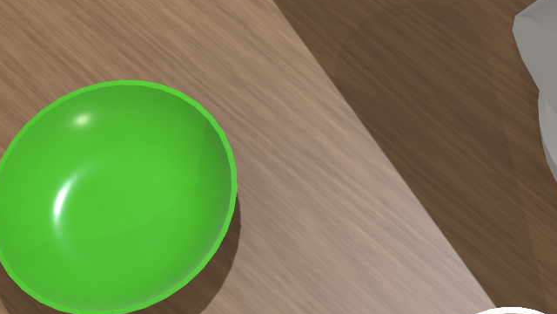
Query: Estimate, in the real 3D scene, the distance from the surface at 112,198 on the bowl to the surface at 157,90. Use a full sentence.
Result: The vector from the surface at 112,198 on the bowl to the surface at 157,90 has a length of 2.6 inches.
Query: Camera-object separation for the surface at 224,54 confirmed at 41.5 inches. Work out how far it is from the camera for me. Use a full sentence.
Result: Along the camera's viewing axis, the surface at 224,54 is 41.5 inches out.
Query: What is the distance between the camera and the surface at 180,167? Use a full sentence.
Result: The surface at 180,167 has a depth from the camera of 40.3 inches.
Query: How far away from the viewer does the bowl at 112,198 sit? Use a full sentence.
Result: The bowl at 112,198 is at a depth of 40.4 inches.
